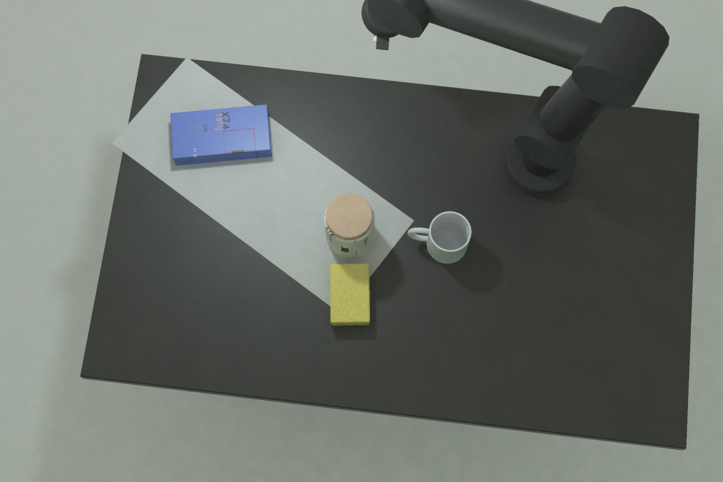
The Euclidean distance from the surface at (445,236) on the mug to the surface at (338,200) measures 0.7ft.
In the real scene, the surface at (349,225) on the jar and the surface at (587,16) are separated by 4.1ft, point to point.
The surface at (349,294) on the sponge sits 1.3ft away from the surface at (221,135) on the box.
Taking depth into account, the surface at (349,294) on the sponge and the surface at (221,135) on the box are 1.3ft apart.
